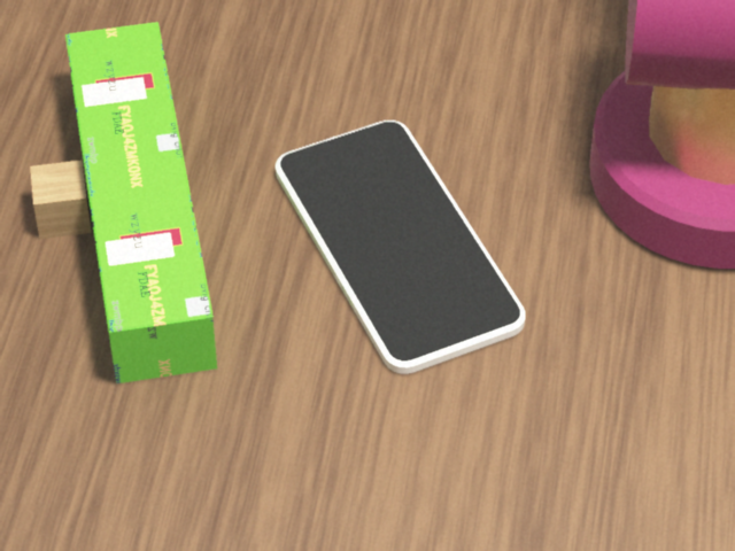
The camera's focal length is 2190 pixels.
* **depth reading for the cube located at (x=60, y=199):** 105.2 cm
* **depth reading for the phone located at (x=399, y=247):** 105.4 cm
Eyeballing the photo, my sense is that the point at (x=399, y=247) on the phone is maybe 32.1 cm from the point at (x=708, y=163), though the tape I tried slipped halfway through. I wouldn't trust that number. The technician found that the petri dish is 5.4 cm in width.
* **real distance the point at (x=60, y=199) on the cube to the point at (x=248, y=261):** 9.5 cm
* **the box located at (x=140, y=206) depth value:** 103 cm
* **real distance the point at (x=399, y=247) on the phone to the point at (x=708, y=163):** 15.2 cm
